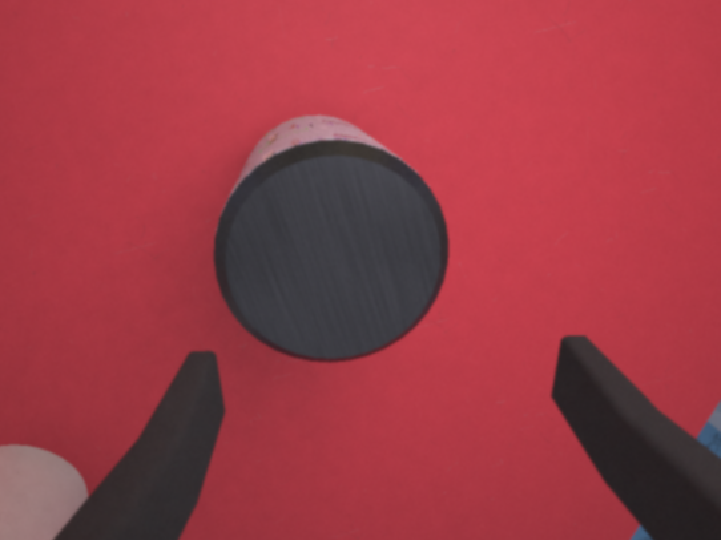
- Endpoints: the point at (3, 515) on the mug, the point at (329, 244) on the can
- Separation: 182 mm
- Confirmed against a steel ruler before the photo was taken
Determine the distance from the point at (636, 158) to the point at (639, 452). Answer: Straight line: 186 mm.
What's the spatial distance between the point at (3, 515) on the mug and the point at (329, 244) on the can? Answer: Using the given value, 182 mm.
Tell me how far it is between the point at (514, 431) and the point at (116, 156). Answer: Straight line: 227 mm.
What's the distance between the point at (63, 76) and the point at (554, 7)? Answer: Straight line: 182 mm.
